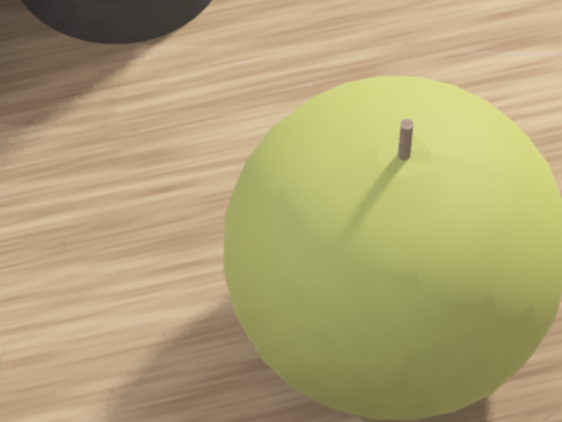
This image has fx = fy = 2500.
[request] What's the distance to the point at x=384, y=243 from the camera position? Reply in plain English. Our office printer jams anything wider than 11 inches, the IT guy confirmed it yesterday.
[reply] Estimated at 18.8 inches.
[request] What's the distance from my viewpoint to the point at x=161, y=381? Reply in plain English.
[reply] That's 20.8 inches.
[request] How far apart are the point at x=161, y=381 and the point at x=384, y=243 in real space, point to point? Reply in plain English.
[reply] Around 3 inches, point to point.
